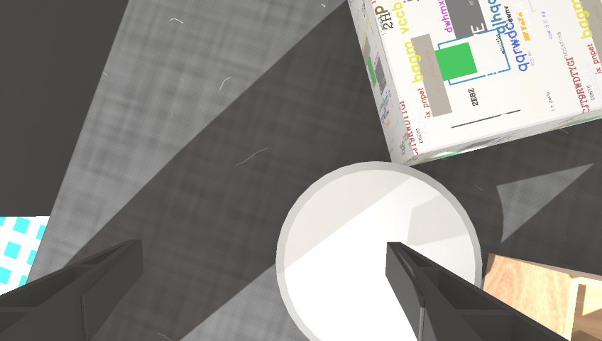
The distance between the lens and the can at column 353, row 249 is 173mm.
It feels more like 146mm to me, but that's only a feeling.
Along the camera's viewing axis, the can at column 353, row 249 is 173mm out.
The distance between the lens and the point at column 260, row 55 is 221mm.
